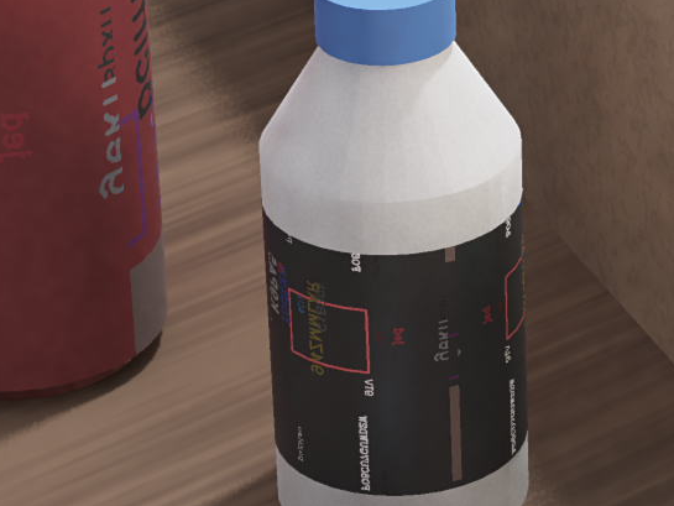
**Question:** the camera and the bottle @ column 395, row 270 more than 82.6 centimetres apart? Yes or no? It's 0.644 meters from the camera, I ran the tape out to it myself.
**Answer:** No

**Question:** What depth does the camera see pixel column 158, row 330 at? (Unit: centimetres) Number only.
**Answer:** 72.5

